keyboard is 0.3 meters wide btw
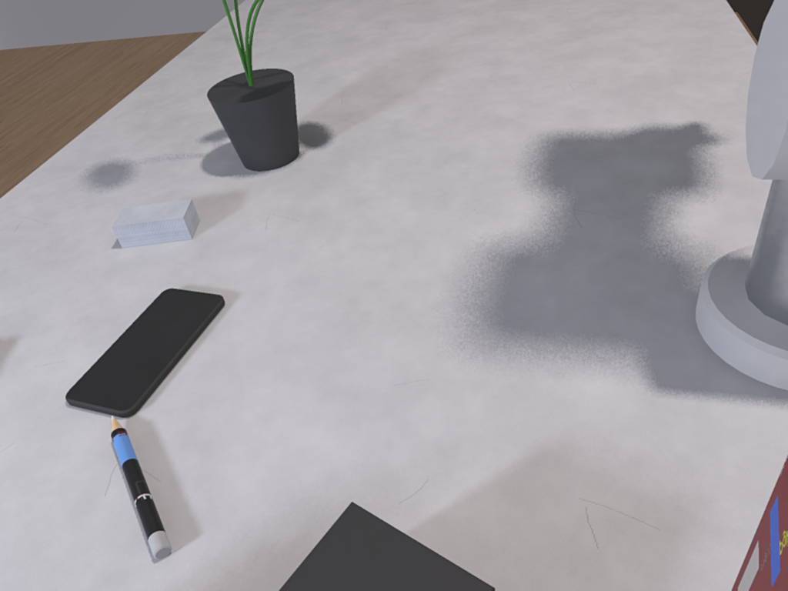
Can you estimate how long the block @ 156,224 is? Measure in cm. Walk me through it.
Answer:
Distance from the camera ≈ 70.0 cm
Opposite edges: (113, 229), (198, 218)
Apparent size = sqrt((198 - 113)^2 + (229 - 218)^2) = 86 px
Focal length ≈ 630 px
True size = distance from the camera * apparent size / focal length = 70.0 * 86 / 630 = 9.6 cm
